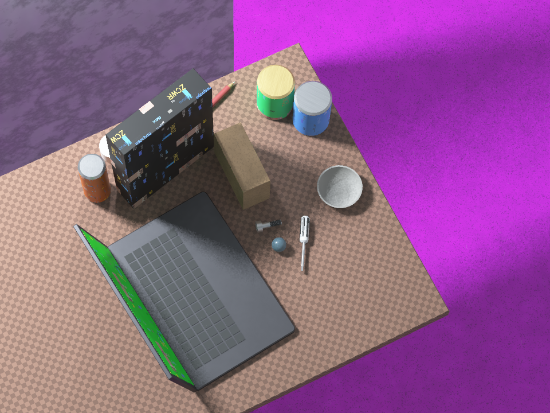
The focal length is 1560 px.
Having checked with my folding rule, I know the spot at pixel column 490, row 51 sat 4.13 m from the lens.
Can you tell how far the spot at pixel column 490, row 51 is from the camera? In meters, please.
4.13 m

